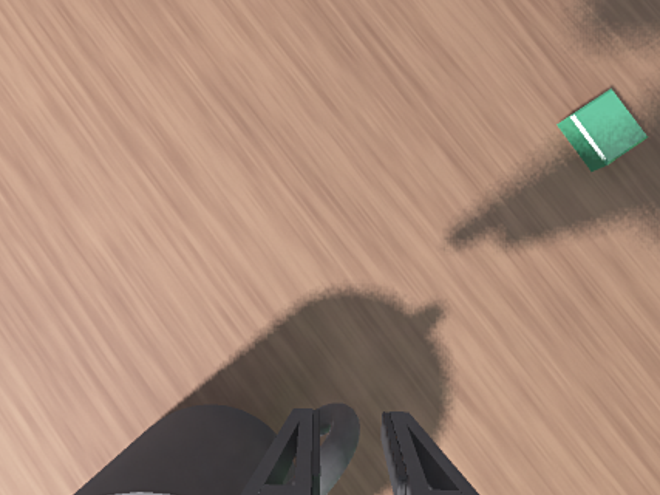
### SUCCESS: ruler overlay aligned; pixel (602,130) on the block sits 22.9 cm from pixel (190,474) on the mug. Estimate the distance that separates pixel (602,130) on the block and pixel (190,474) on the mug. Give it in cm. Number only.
22.9

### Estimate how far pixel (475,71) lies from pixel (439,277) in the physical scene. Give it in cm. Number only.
10.9

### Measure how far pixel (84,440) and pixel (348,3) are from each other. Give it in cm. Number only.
24.8

